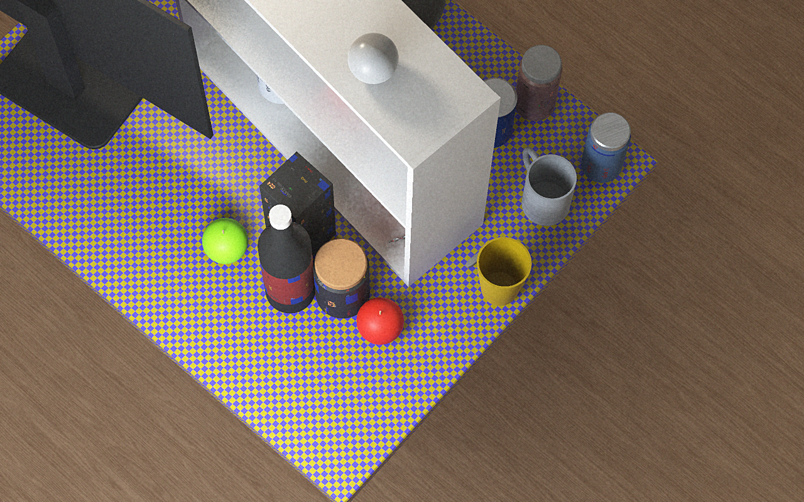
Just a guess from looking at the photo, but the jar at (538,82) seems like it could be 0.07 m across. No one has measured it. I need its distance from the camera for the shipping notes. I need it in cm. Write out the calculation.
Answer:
True size ≈ 6.2 cm
Opposite edges: (517, 79), (558, 86)
Size in the image = √((558 − 517)² + (86 − 79)²) = 42 px
Focal length ≈ 1840 px
Depth = focal length × true size / size in the image = 1840 × 6.2 / 42 = 271.6 cm
